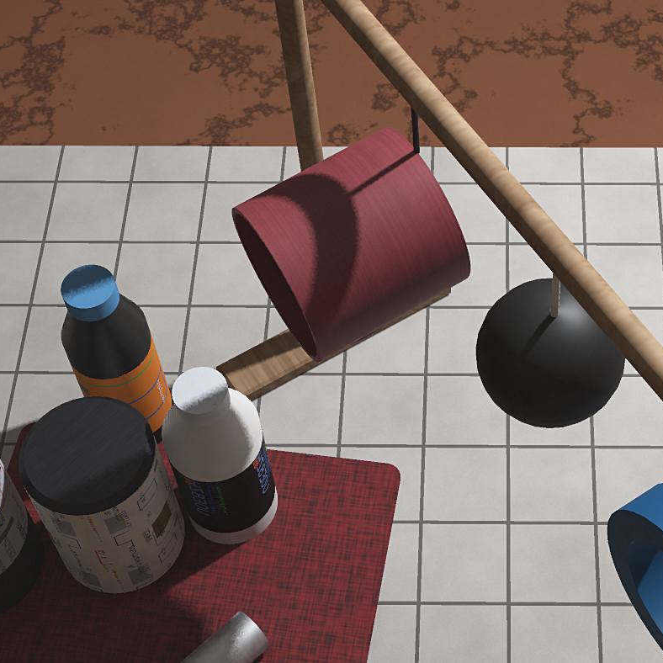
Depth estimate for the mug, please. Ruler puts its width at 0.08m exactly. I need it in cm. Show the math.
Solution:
Physical span = 8.0 cm (as stated)
Opposite edges: (313, 164), (394, 318)
Span in the image = √((394 - 313)² + (318 - 164)²) = 174 px
Focal length ≈ 1540 px
Depth = focal length × physical span / span in the image = 1540 × 8.0 / 174 = 70.8 cm
